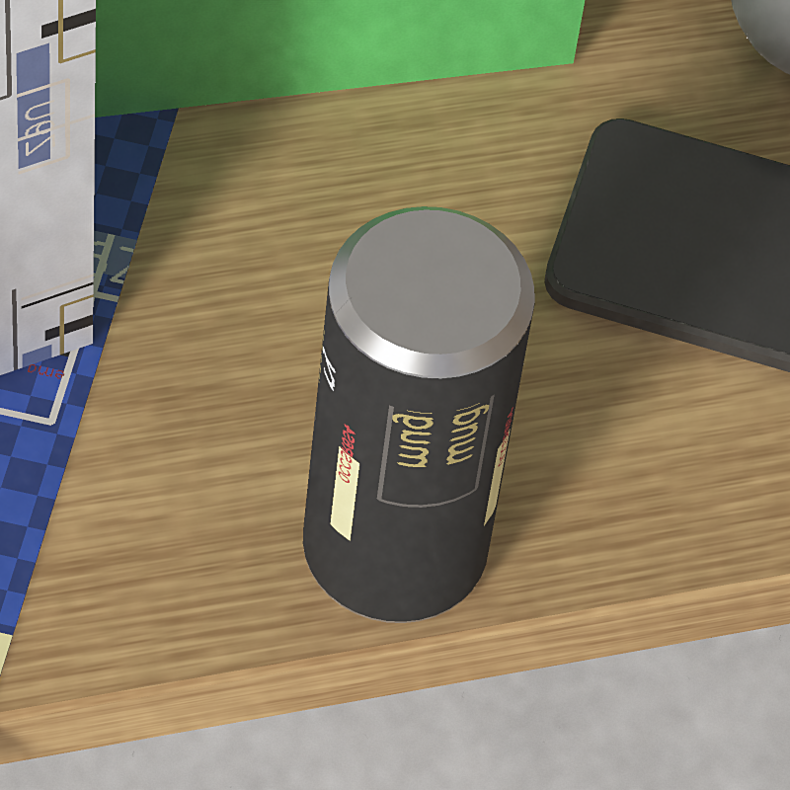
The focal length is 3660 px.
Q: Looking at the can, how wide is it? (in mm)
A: ~52 mm
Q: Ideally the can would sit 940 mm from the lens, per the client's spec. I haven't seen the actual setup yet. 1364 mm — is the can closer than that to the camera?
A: yes
